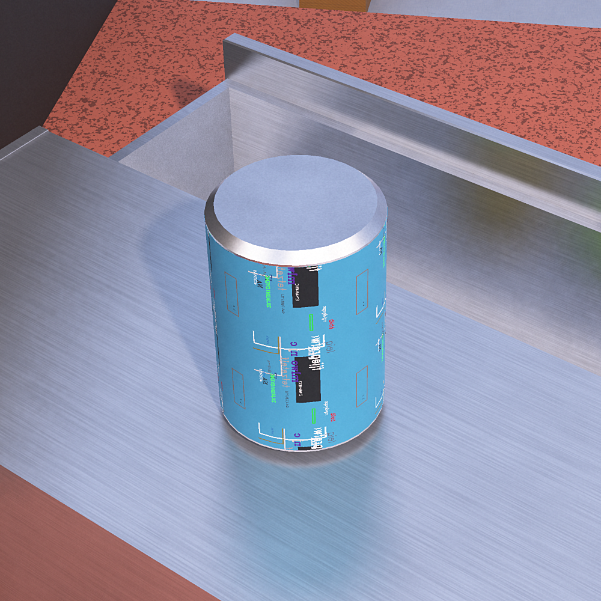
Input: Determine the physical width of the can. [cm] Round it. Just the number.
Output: 7
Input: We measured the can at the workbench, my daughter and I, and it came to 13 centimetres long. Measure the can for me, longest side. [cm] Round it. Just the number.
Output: 13
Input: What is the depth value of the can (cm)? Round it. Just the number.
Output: 58
